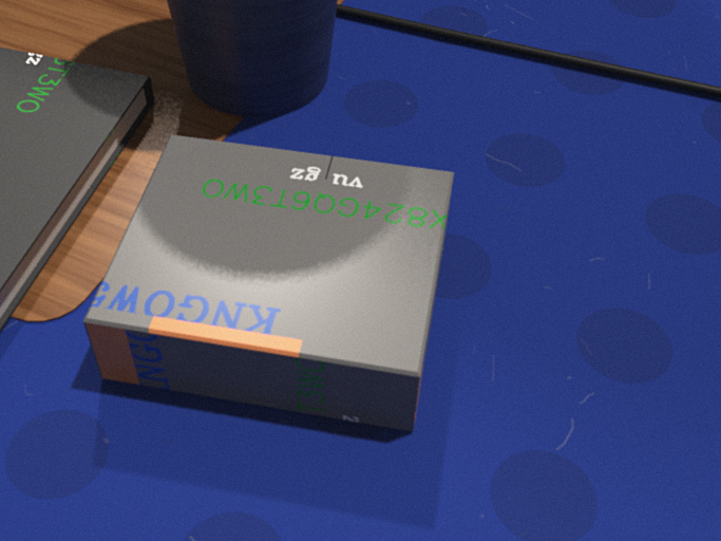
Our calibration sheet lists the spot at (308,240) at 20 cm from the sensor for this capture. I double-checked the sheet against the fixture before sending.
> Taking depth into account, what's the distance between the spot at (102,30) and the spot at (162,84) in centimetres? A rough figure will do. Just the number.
3
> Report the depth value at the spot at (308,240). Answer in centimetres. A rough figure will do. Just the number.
20
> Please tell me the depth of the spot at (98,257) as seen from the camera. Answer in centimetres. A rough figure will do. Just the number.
22
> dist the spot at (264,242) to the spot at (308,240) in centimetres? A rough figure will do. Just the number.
1
